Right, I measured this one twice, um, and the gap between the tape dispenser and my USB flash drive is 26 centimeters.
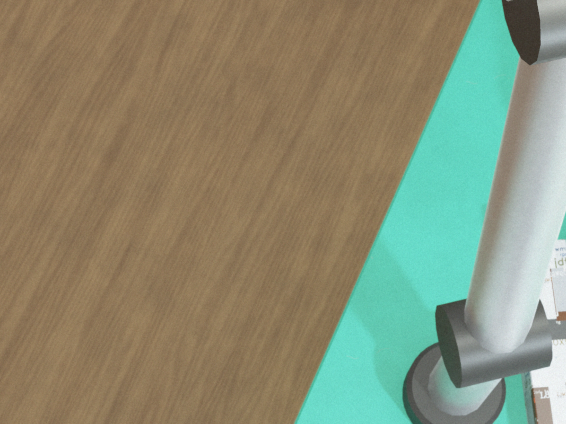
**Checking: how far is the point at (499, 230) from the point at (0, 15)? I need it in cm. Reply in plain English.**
It comes to 149.2 centimetres.

